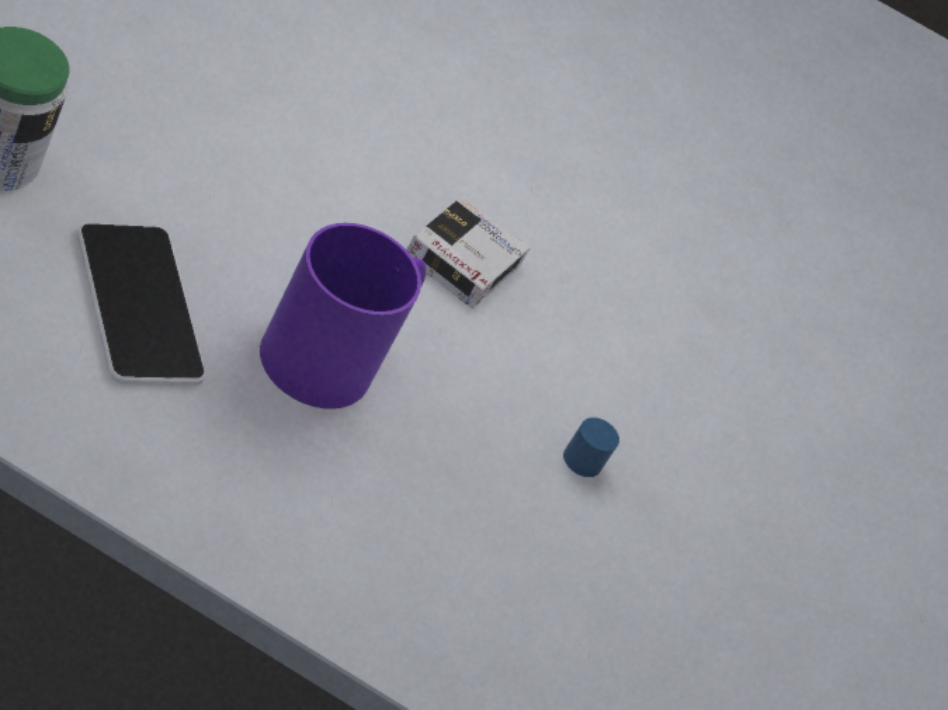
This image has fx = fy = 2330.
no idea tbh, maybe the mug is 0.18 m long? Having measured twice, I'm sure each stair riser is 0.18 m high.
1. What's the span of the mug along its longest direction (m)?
0.14 m
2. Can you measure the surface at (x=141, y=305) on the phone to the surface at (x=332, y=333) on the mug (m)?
0.16 m
